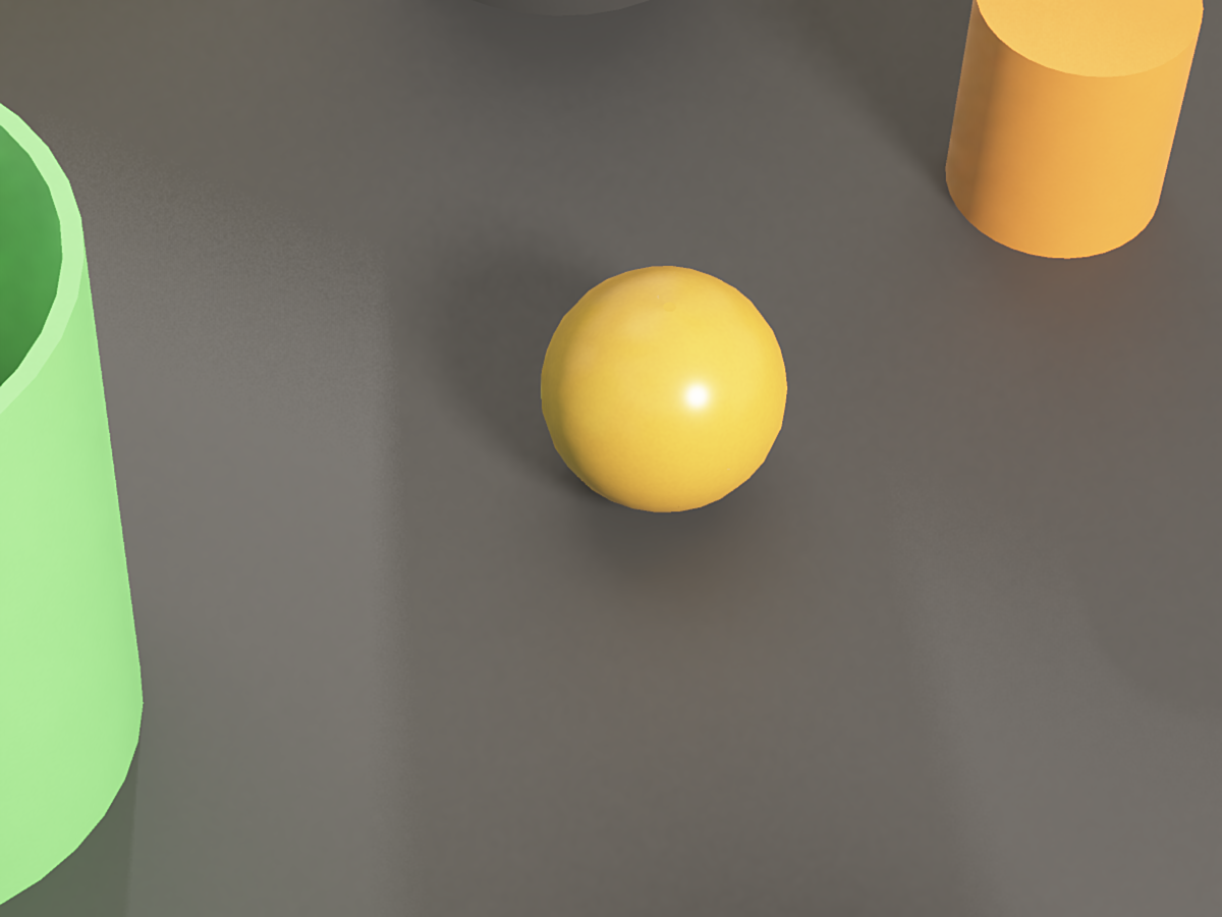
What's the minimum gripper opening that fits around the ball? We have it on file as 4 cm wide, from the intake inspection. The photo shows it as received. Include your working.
Actual size ≈ 4.0 cm (as stated)
Answer: 4.0 cm
